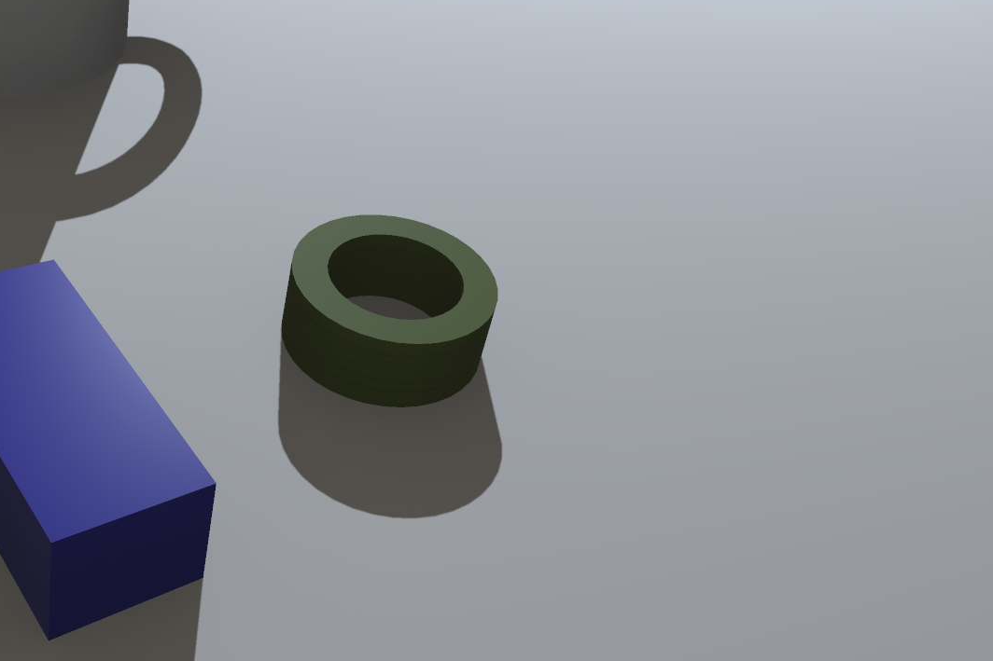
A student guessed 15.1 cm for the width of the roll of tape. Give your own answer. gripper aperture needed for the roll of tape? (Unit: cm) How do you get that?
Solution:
Depth ≈ 28.1 cm
Edges: (289, 283), (485, 339)
Span in pixels = √((485 − 289)² + (339 − 283)²) = 204 px
Focal length ≈ 1250 px
Physical span = depth × span in pixels / focal length = 28.1 × 204 / 1250 = 4.6 cm
